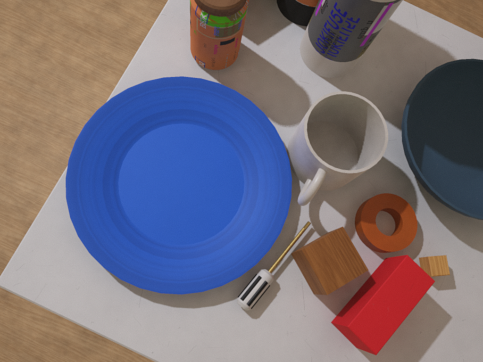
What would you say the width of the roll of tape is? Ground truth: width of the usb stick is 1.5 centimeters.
Approximately 7 centimeters.
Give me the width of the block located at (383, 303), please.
Approximately 5.7 centimeters.
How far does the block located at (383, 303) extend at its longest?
Approximately 10.5 centimeters.
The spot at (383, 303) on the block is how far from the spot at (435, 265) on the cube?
Approximately 9.2 centimeters.
